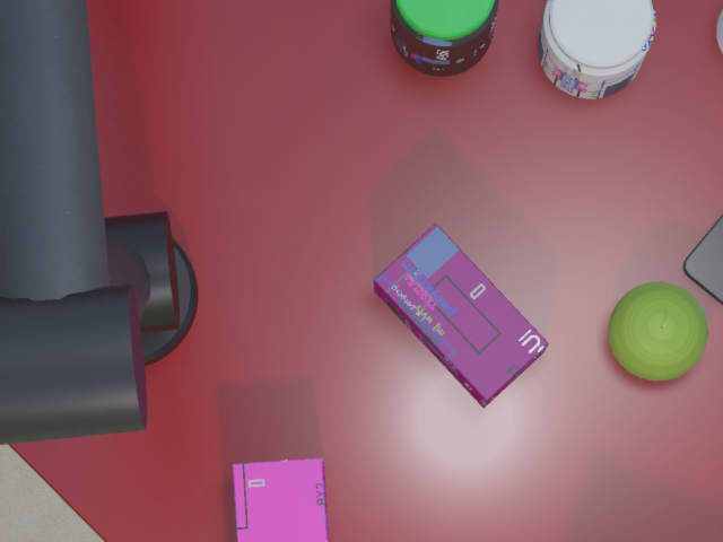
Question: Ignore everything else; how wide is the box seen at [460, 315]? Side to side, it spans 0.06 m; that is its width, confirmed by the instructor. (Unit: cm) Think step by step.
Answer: True size = 6.0 cm (from the question)
There's nothing to calculate: the width is 6.0 cm.
